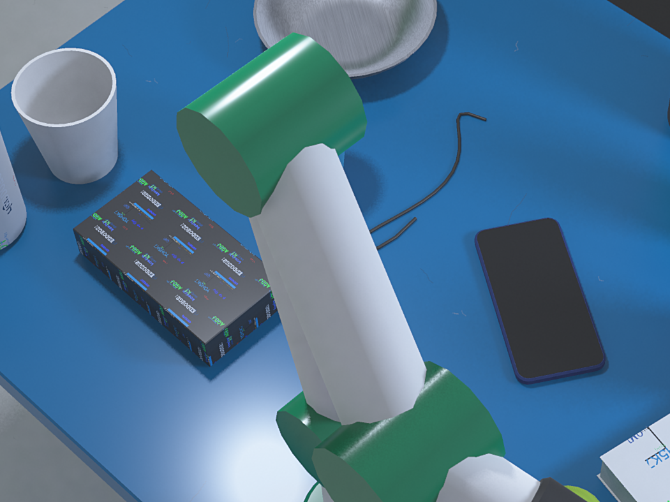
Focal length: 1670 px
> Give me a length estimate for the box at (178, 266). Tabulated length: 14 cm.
14 cm
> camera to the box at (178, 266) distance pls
roughly 112 cm
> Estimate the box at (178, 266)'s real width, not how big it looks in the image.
roughly 8 cm
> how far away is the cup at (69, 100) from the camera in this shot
roughly 120 cm
